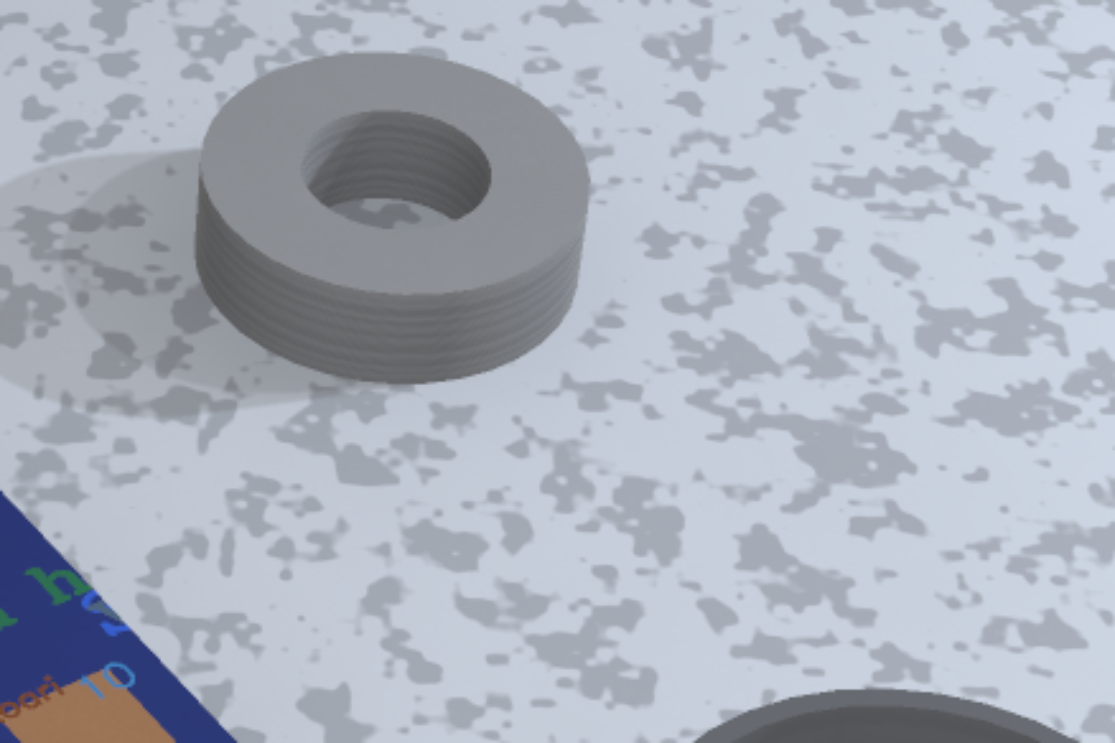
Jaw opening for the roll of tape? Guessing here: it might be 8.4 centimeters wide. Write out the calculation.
Distance: about 73.2 cm
Opposite edges: (199, 196), (581, 239)
Apparent size = sqrt((581 - 199)^2 + (239 - 196)^2) = 384 px
Focal length: about 4470 px
Physical size = distance * apparent size / focal length = 73.2 * 384 / 4470 = 6.3 cm
